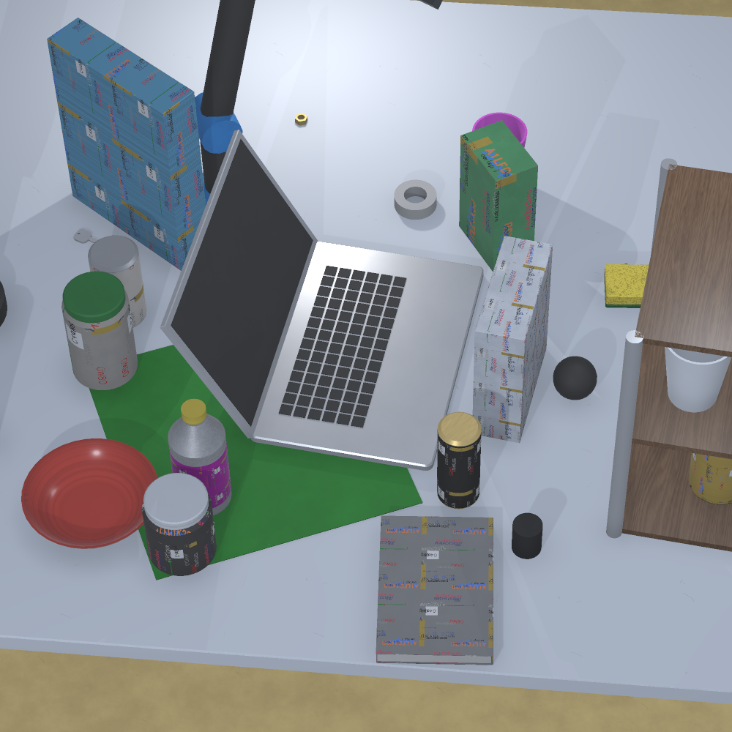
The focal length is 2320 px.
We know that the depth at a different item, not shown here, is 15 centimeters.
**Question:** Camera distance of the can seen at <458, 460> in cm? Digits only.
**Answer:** 281

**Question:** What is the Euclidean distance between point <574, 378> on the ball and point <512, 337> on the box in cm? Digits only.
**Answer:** 18

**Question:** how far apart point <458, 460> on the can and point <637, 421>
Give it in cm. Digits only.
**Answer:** 23

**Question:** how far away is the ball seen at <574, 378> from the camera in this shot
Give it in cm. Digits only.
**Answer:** 296

